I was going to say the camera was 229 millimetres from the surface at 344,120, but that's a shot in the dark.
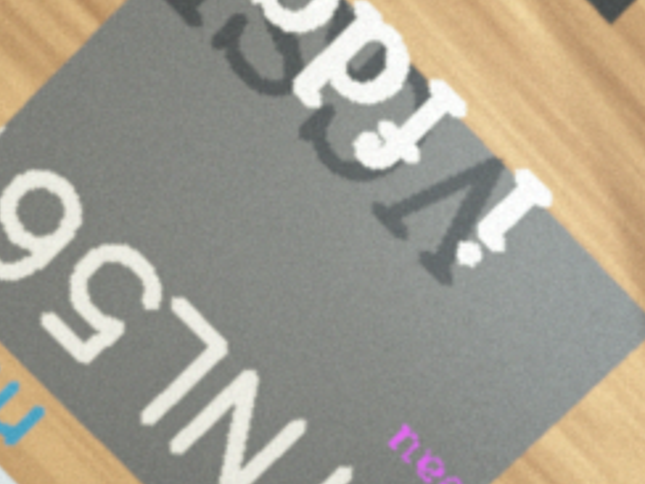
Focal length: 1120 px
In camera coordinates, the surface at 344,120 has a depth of 120 millimetres.
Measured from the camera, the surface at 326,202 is 120 millimetres away.
